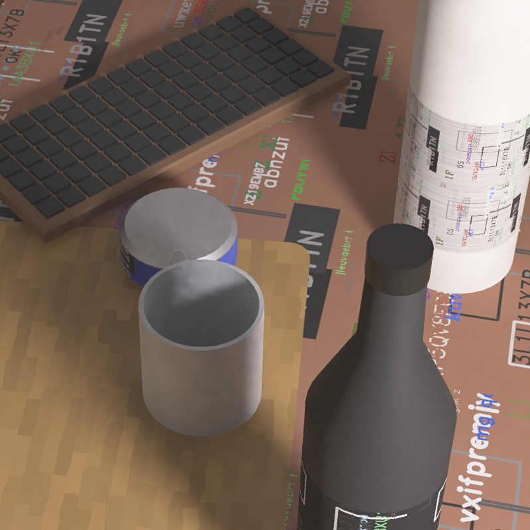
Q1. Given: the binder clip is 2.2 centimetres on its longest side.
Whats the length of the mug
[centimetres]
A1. 11.5 centimetres.

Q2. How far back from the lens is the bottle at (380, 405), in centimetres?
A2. 72.8 centimetres.

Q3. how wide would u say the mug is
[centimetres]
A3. 7.7 centimetres.

